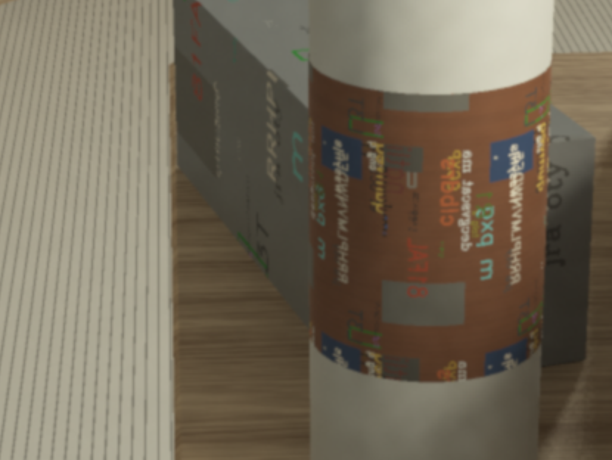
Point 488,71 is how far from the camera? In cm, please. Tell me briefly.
53.7cm.
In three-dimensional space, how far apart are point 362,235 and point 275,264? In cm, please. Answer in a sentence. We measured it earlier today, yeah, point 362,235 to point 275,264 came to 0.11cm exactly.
Roughly 16.2cm. The 0.11cm figure must have the wrong number or unit.
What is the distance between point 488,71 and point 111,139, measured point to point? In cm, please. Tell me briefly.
Around 278.9cm, point to point.
